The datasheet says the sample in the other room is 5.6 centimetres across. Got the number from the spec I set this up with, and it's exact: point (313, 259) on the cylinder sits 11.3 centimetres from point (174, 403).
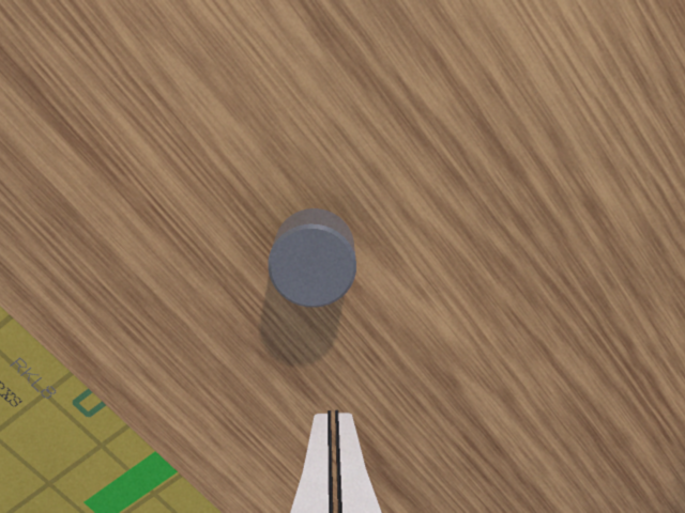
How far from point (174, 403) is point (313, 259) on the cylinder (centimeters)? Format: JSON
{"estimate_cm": 11.3}
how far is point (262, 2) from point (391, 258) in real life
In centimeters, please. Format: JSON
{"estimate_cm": 11.8}
